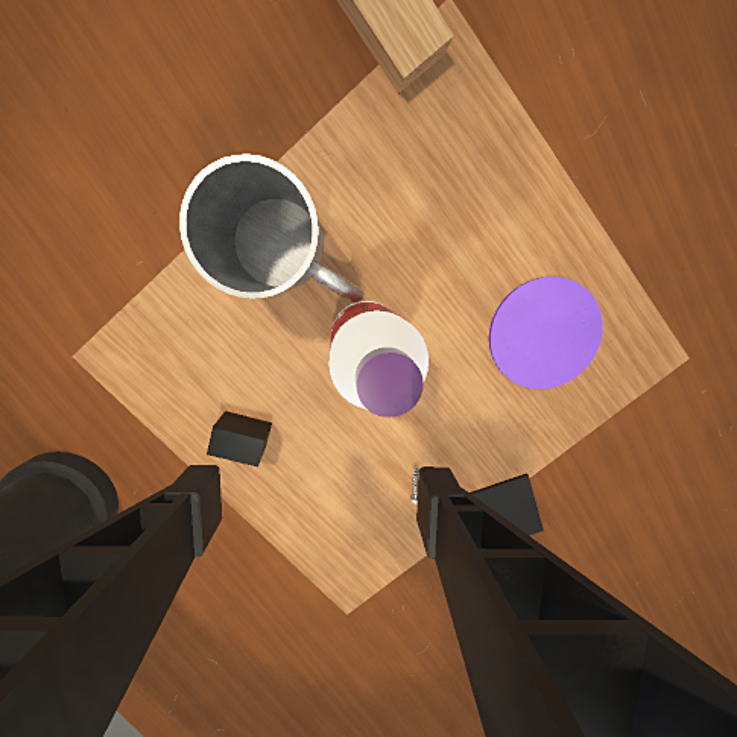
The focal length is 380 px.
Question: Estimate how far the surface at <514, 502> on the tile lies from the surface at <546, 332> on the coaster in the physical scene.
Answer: 6.1 inches.

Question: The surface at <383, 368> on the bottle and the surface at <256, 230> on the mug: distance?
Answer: 6.9 inches.

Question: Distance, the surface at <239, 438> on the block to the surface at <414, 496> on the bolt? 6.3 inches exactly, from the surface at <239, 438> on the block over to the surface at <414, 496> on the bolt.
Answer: 6.3 inches.

